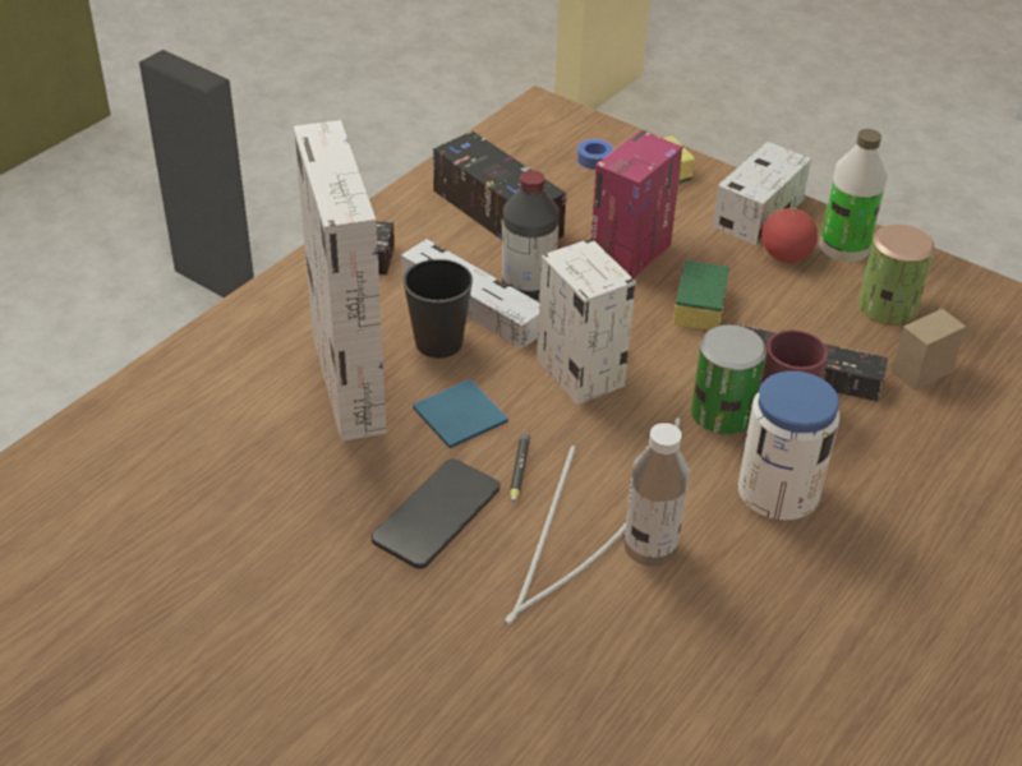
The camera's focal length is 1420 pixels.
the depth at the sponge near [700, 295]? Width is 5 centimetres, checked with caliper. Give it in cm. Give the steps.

Actual size ~ 5.0 cm (as stated)
Edges: (678, 291), (724, 299)
Apparent size = sqrt((724 - 678)**2 + (299 - 291)**2) = 47 px
Distance = focal length * actual size / apparent size = 1420 * 5.0 / 47 = 151.1 cm
